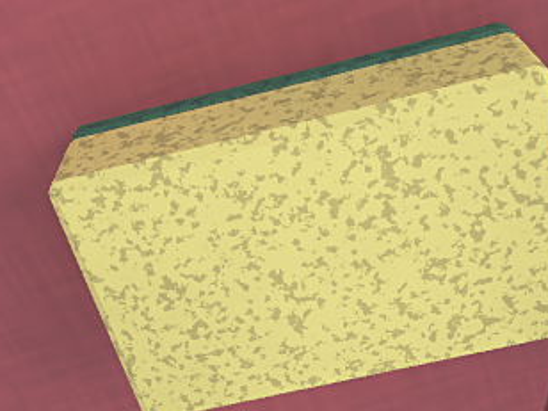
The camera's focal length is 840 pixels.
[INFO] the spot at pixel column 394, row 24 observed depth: 17.1 cm.
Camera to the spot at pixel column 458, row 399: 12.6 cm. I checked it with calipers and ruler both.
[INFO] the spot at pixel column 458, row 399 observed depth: 12.6 cm.
